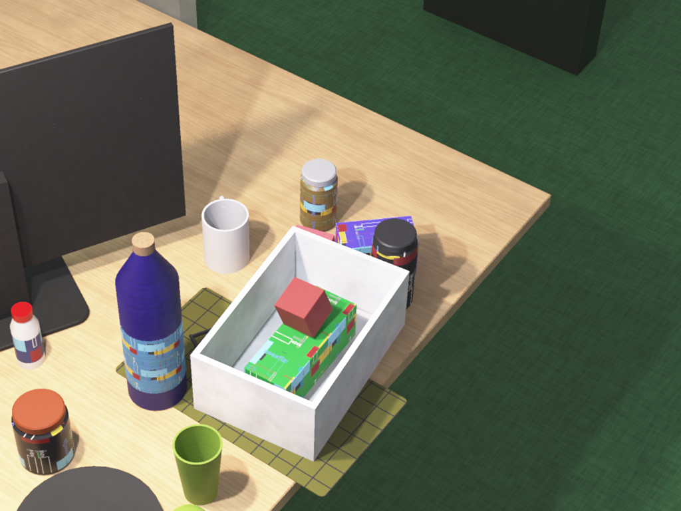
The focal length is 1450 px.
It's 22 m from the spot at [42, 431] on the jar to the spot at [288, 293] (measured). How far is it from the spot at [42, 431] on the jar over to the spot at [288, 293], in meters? Roughly 0.4 m. The 22 m figure must have the wrong number or unit.
